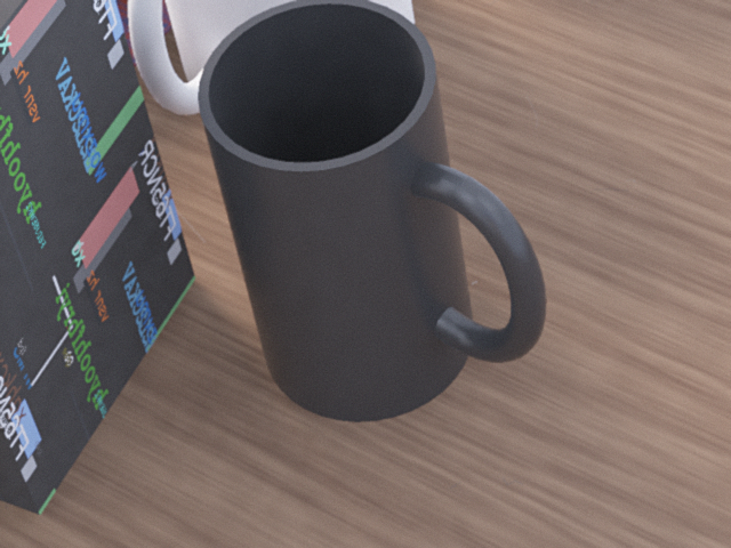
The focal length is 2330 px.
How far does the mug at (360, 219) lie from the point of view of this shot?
Somewhere near 63 centimeters.
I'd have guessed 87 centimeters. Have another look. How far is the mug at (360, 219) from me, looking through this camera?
The depth is 63 centimeters.
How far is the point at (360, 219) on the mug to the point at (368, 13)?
About 6 centimeters.
